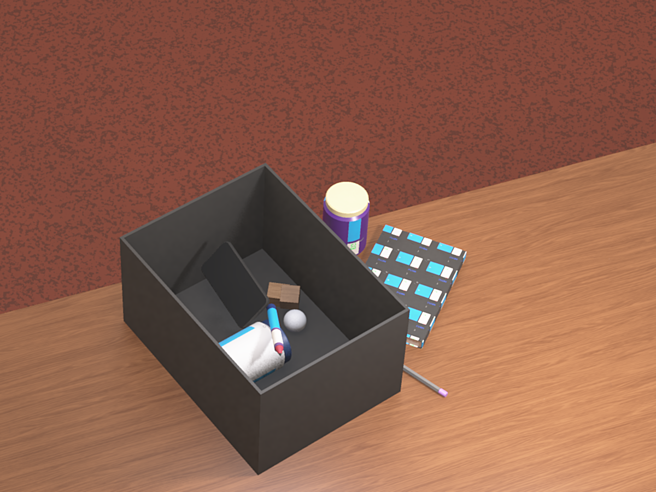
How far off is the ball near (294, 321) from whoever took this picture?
Depth: 3.55 m.

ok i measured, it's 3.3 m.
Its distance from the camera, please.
That's 3.3 m.

